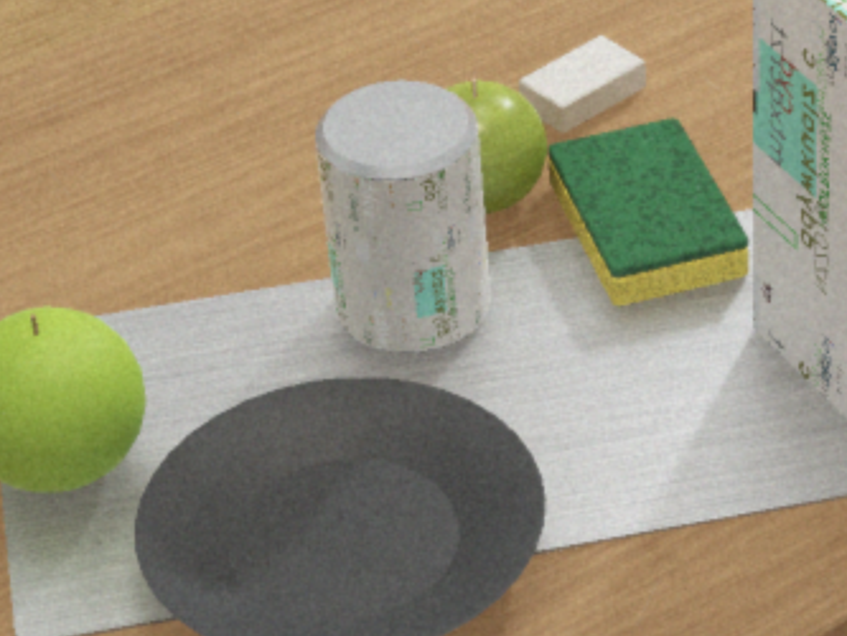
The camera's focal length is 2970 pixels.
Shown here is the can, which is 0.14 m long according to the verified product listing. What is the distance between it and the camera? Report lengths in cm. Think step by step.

Physical span = 14.0 cm (as stated)
Opposite edges: (392, 81), (413, 353)
Apparent span = √((413 − 392)² + (353 − 81)²) = 273 px
Depth = focal length × physical span / apparent span = 2970 × 14.0 / 273 = 152.3 cm
